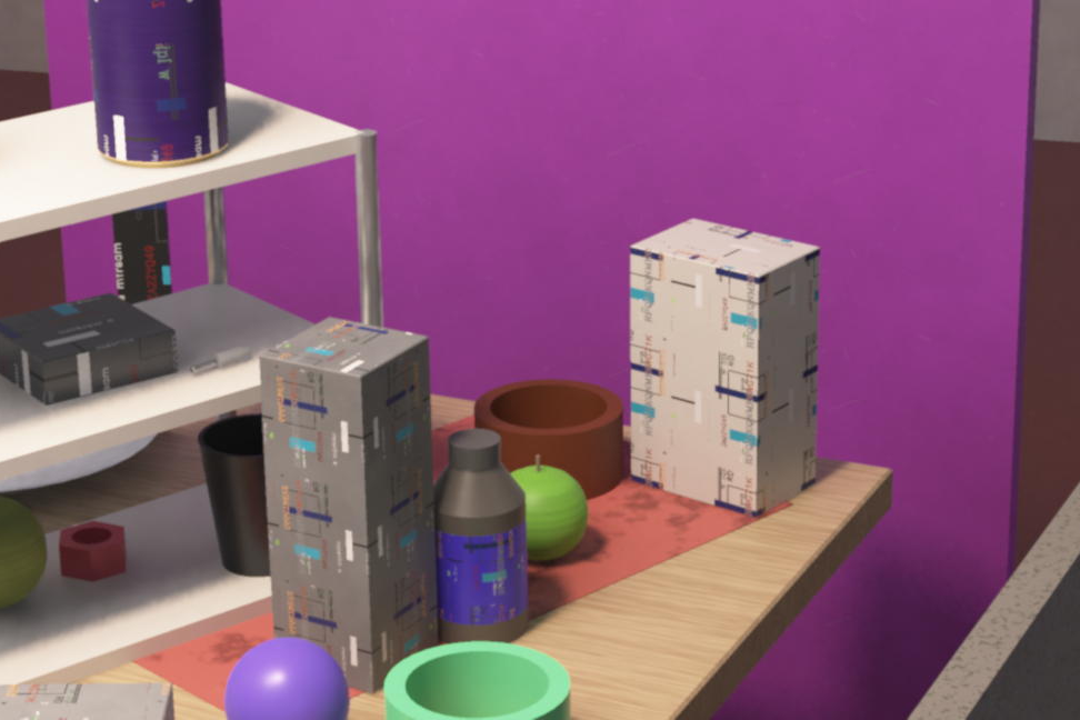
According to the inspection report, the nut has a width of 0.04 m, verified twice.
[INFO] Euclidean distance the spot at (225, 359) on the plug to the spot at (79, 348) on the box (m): 0.09
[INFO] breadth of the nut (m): 0.04
